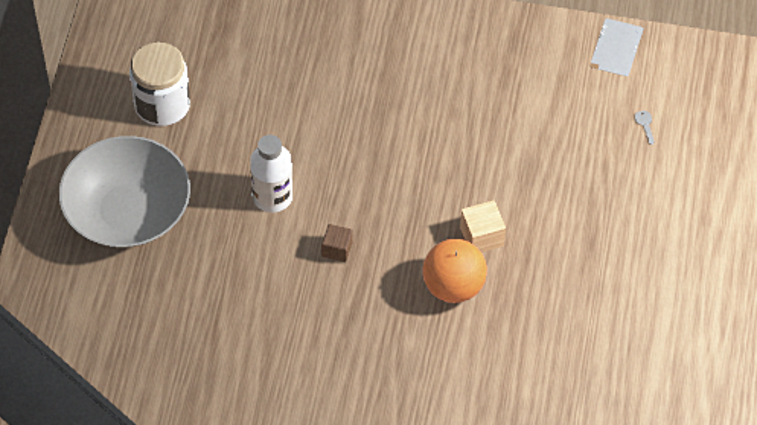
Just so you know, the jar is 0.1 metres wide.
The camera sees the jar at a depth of 3.94 metres.
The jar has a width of 0.1 metres.
